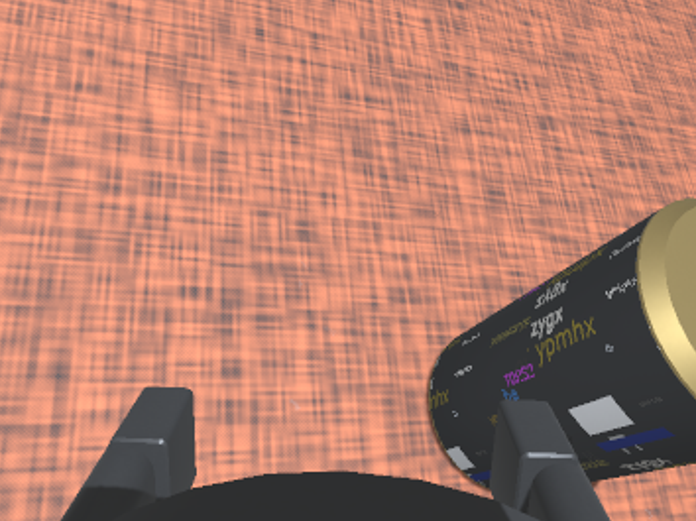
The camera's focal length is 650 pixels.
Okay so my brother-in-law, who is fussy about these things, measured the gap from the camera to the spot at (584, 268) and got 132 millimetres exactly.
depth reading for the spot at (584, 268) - 132 millimetres.
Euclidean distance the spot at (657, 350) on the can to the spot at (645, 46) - 233 millimetres.
